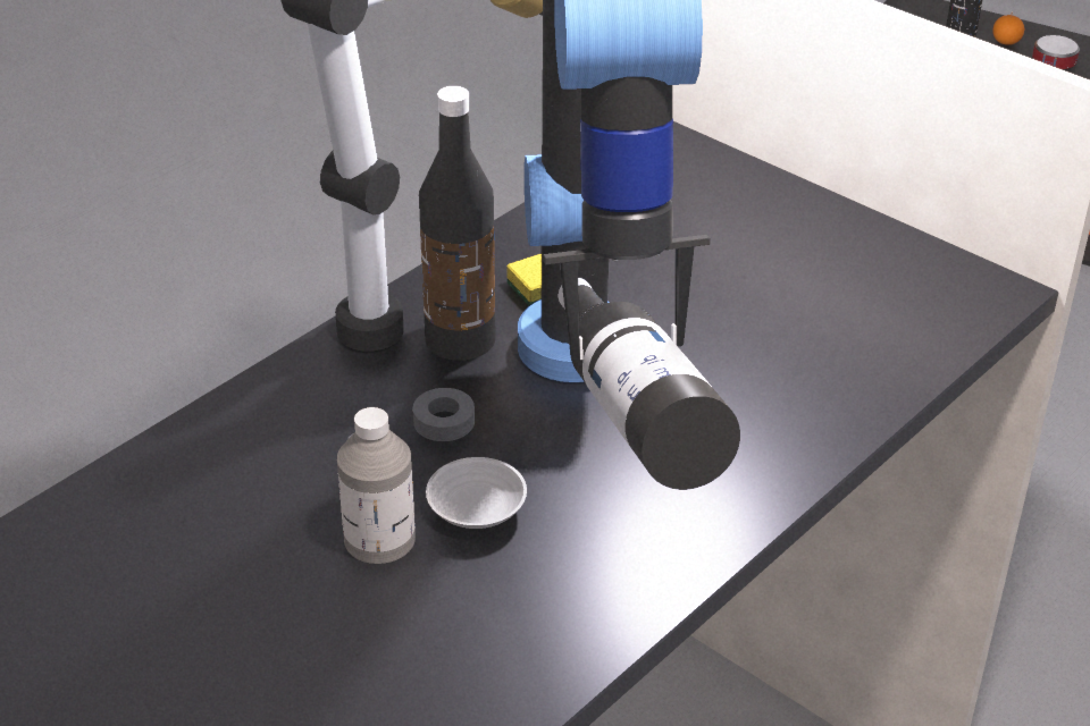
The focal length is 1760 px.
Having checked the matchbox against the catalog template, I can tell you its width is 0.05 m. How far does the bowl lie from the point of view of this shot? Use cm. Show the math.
Real span ≈ 9.6 cm
Edge pixels: (426, 492), (526, 492)
Span in pixels = 526 − 426 = 100 px
Depth = focal length × real span ÷ span in pixels = 1760 × 9.6 ÷ 100 = 169.0 cm
